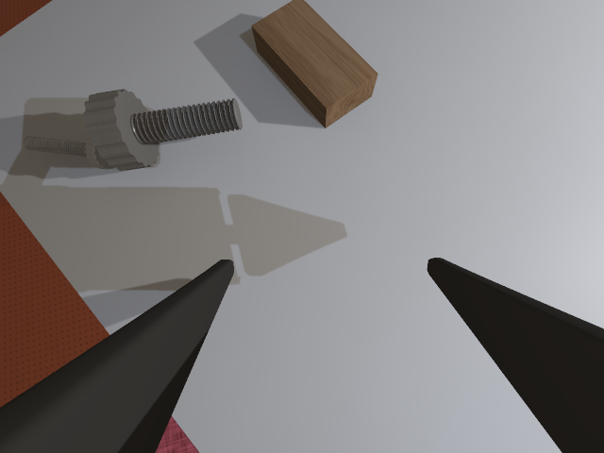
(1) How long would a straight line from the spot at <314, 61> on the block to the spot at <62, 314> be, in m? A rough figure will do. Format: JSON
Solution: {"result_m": 1.33}
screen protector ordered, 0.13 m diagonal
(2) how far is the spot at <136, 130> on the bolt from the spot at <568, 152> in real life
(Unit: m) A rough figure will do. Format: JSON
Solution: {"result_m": 0.28}
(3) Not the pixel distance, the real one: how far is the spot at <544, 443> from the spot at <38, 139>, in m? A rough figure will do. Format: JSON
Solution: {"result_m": 0.36}
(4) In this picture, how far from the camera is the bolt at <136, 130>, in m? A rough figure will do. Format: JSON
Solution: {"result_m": 0.18}
